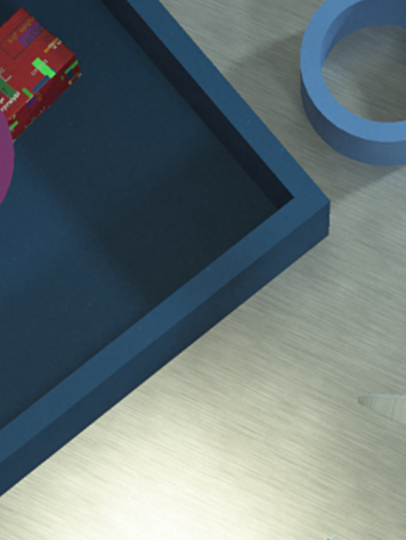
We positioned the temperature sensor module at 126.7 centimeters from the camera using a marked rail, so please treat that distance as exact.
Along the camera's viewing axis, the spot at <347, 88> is 119.5 centimeters out.
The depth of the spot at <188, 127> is 119.1 centimeters.
